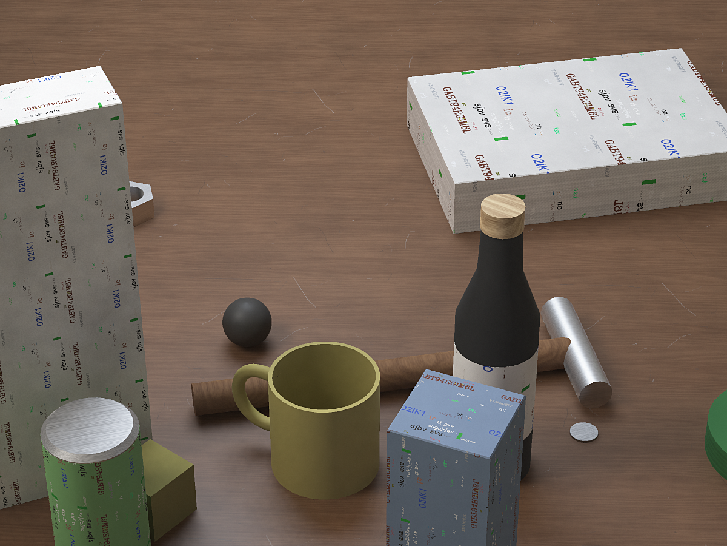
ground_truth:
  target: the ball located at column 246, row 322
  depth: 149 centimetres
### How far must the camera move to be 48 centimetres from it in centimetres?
Going by the figure you gave, it's 101 centimetres.

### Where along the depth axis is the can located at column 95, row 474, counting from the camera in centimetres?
The camera sees the can located at column 95, row 474 at a depth of 124 centimetres.

